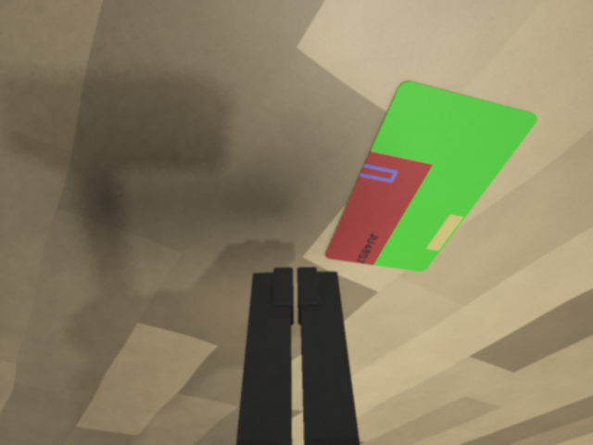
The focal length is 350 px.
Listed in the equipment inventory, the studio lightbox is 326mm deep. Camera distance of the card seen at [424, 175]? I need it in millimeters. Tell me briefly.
It's roughly 137mm from the lens.
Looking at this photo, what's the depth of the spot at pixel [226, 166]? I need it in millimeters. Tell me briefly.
About 131mm.
